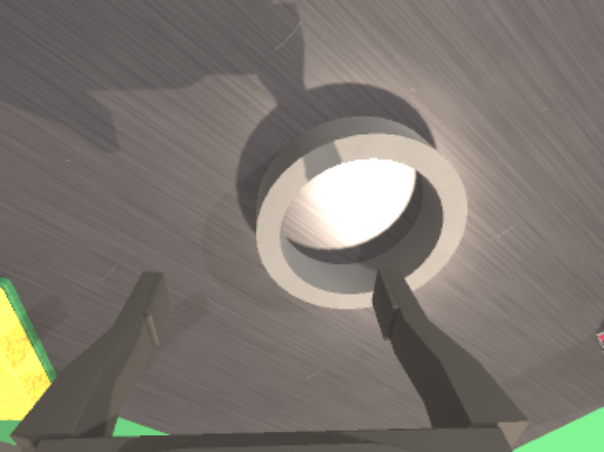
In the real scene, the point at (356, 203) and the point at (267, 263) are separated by 5.6cm, point to point.
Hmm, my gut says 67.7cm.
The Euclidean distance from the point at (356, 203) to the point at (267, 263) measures 5.6cm.
